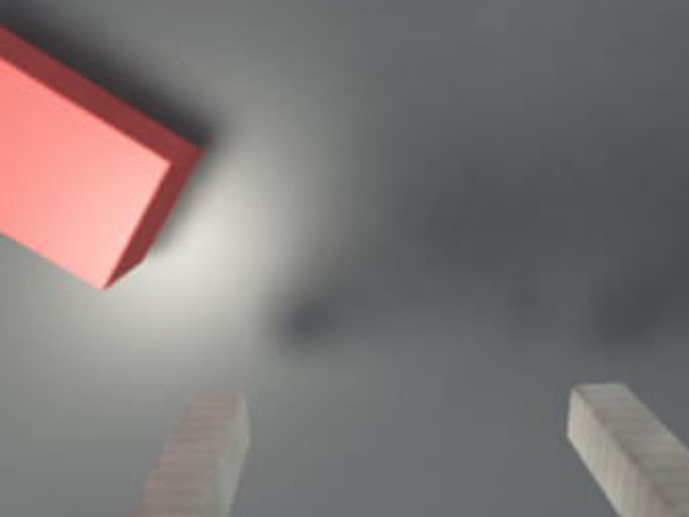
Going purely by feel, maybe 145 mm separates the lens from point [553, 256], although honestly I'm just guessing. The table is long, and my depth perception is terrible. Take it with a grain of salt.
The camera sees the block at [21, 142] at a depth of 92 mm.
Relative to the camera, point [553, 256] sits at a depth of 112 mm.
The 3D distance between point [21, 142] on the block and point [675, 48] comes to 129 mm.
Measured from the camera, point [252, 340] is 124 mm away.
